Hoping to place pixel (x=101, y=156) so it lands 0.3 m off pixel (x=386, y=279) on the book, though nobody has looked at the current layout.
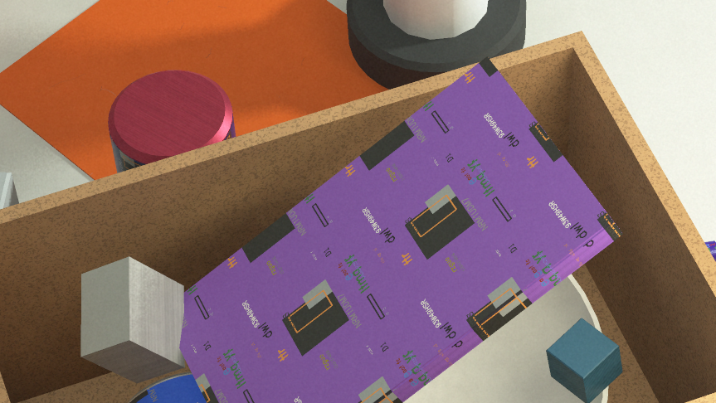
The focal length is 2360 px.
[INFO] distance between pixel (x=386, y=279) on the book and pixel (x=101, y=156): 0.4 m
